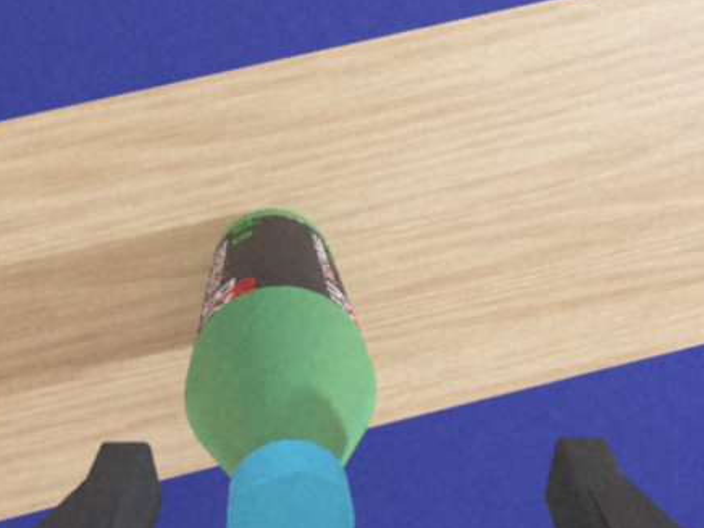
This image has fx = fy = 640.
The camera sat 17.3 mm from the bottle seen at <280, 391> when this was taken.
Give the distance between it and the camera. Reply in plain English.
That 17.3 mm doesn't fit this picture. I'd estimate 17.3 centimeters.

